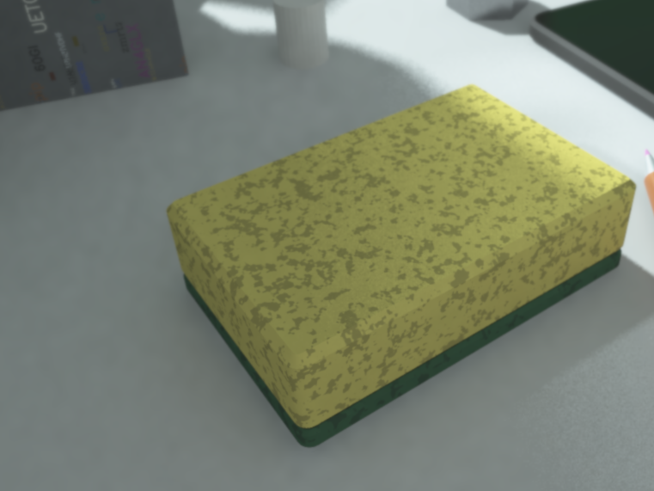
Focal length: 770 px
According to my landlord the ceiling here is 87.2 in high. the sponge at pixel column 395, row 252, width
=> About 2.7 in.
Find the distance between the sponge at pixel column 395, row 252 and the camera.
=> Roughly 6.8 in from the viewpoint.
